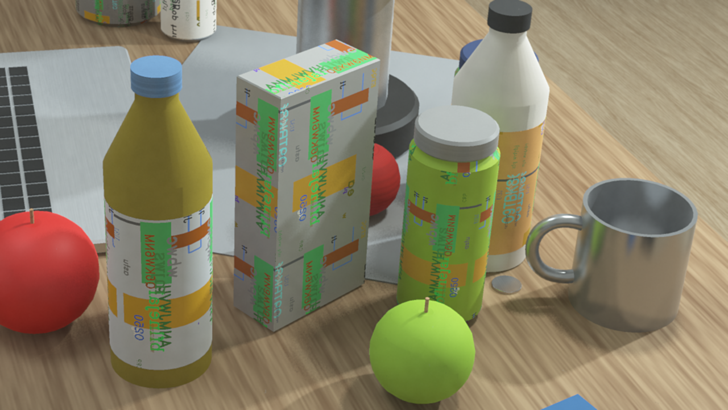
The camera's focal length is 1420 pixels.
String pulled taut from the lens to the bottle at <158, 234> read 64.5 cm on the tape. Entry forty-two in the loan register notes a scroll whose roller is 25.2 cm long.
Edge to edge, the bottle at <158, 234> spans 4.9 cm.
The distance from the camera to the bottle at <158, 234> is 64.5 cm.
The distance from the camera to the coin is 78.2 cm.
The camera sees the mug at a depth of 73.3 cm.
